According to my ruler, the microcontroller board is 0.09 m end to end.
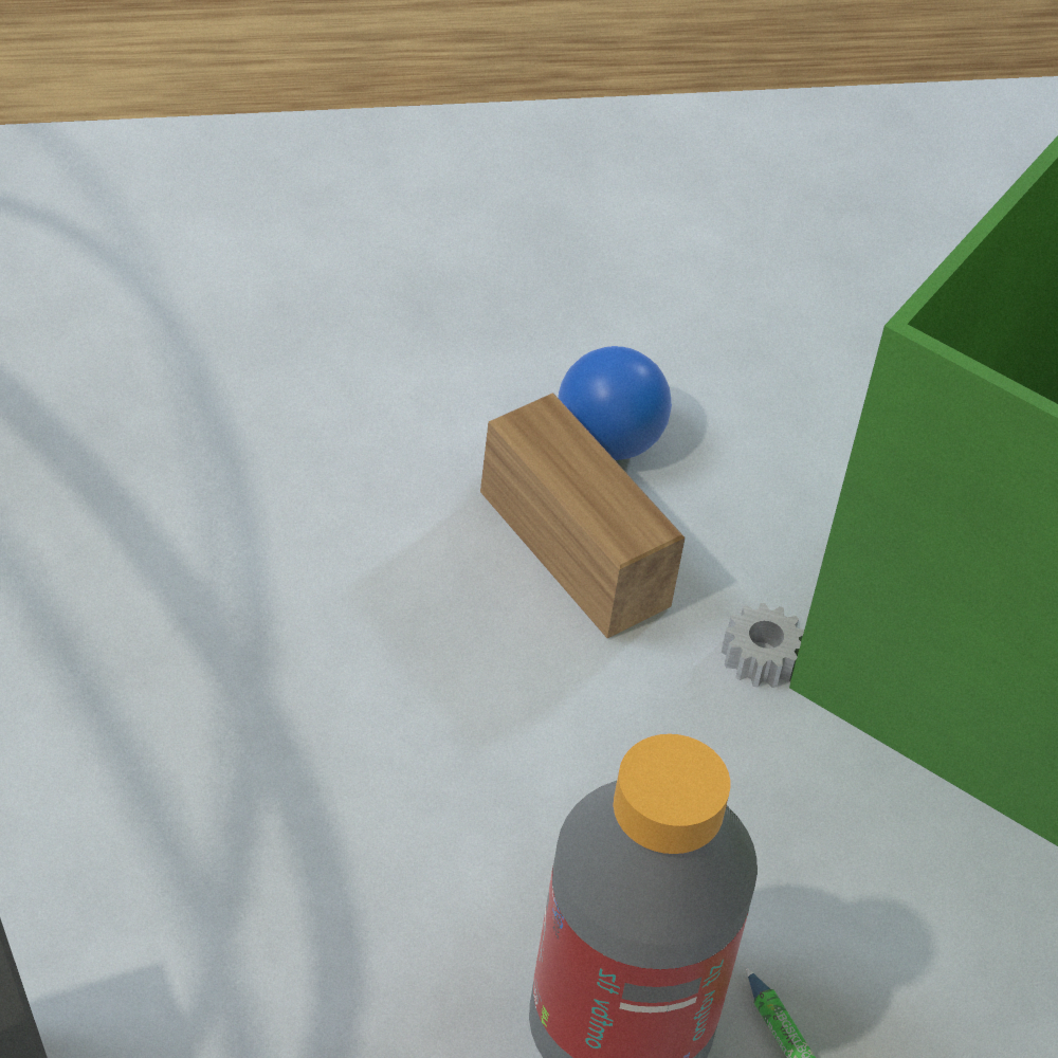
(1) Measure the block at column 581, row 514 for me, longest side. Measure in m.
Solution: It measures roughly 0.09 m.
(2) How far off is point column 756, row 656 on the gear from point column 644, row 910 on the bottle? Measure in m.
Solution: Approximately 0.18 m.
